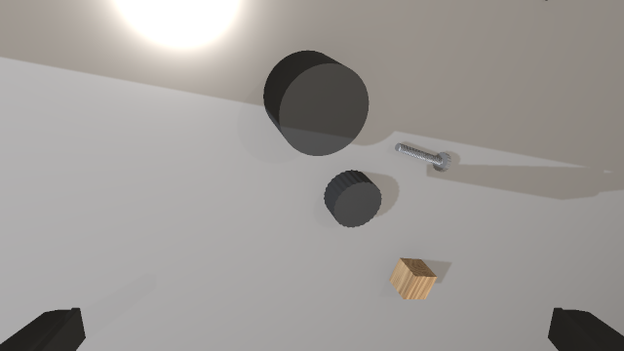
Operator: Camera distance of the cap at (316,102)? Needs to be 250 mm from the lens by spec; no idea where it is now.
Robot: 179 mm
